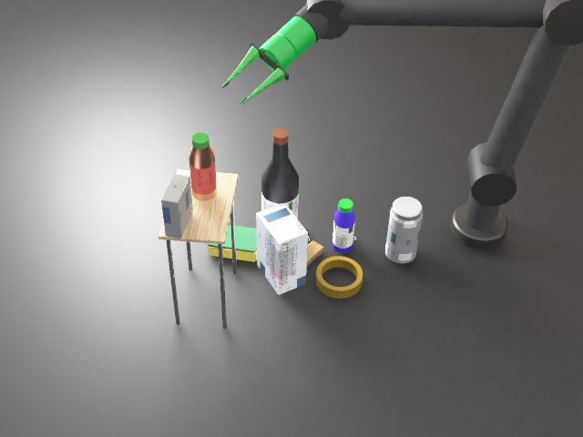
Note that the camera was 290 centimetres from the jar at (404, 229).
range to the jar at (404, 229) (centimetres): 290
